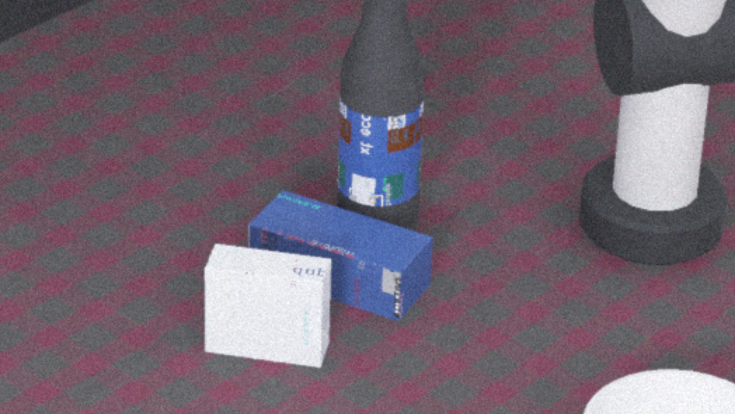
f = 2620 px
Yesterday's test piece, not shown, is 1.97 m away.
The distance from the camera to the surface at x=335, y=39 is 2.16 m.
